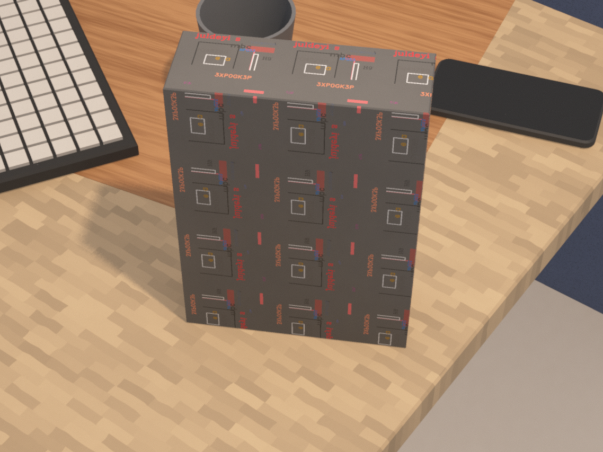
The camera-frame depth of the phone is 1033mm.
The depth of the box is 769mm.
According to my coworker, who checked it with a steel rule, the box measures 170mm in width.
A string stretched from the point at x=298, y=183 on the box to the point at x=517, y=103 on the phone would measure 361mm.
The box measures 170mm across.
